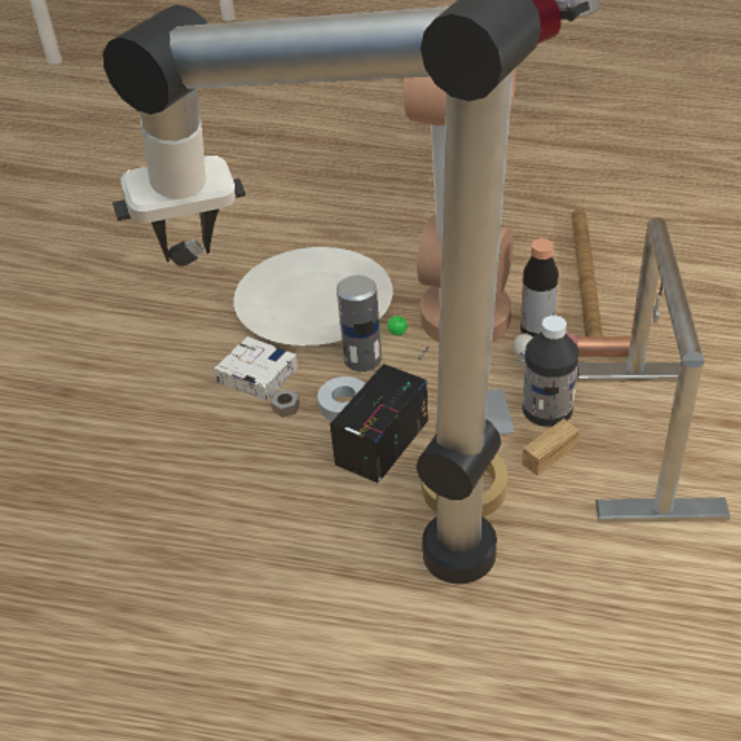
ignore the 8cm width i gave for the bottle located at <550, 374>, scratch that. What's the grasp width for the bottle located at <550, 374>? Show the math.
Depth: about 130.4 cm
Edges: (525, 369), (576, 373)
Size in pixels = sqrt((576 - 525)^2 + (373 - 369)^2) = 51 px
Focal length: about 1030 px
True size = depth * size in pixels / focal length = 130.4 * 51 / 1030 = 6.5 cm
